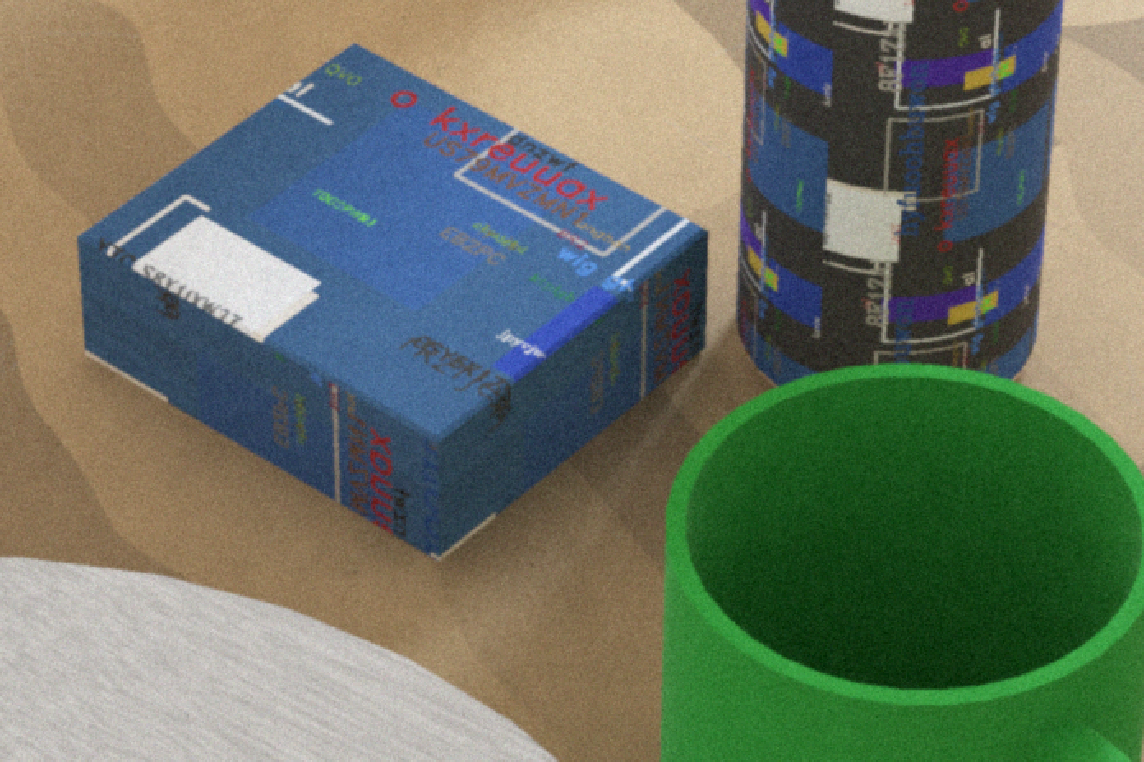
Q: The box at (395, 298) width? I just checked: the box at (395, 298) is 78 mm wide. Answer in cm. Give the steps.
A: Actual span = 7.8 cm, as given
No estimate is needed, so the answer is 7.8 cm.
